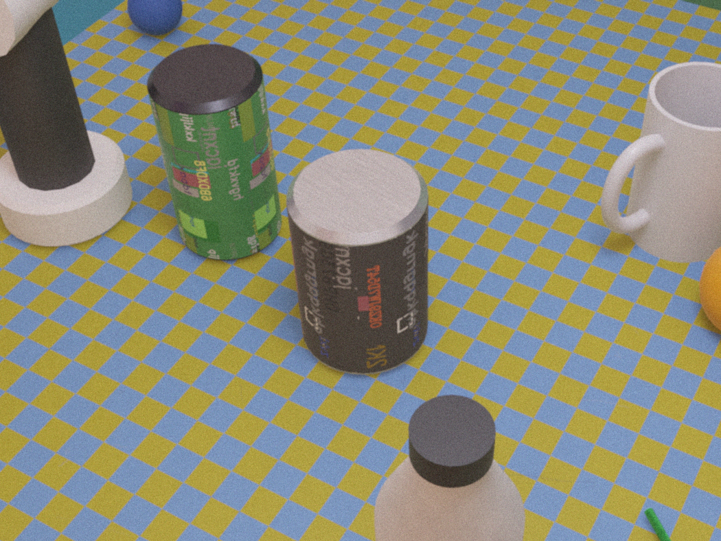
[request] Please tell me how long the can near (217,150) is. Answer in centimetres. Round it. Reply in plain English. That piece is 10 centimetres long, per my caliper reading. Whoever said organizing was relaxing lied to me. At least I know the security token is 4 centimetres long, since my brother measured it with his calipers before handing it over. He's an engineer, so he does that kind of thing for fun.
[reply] The span of the can near (217,150) along its longest direction is 10 centimetres.
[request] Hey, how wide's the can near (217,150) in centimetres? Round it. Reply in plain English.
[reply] The physical width of the can near (217,150) comes out to 5 centimetres.
